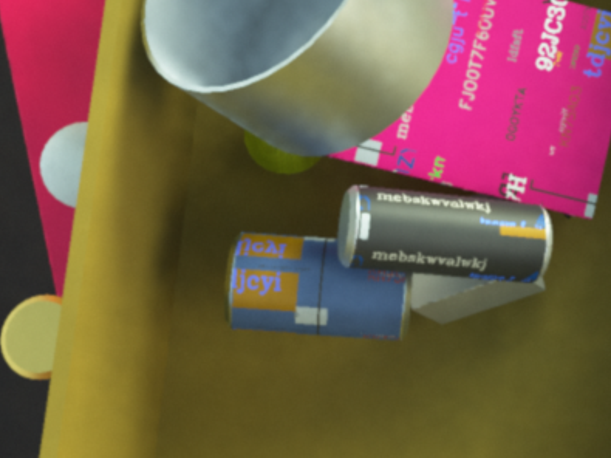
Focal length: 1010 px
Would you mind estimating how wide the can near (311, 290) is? 6.5 cm.
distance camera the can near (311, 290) 66.2 cm.
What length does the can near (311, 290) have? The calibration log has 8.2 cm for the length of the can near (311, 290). 8.2 cm.
